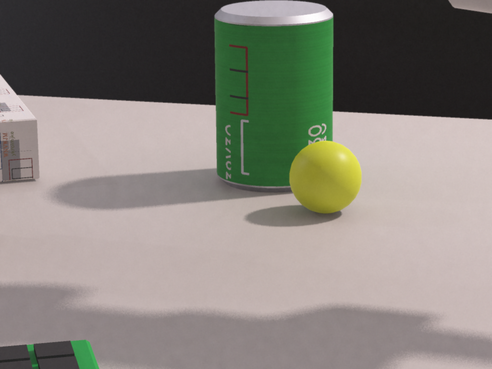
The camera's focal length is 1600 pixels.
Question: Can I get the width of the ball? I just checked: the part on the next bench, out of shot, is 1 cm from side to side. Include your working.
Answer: Distance from the camera ≈ 93.5 cm
Opposite edges: (289, 177), (361, 177)
Span in the image = 361 - 289 = 72 px
Real span = distance from the camera * span in the image / focal length = 93.5 * 72 / 1600 = 4.2 cm
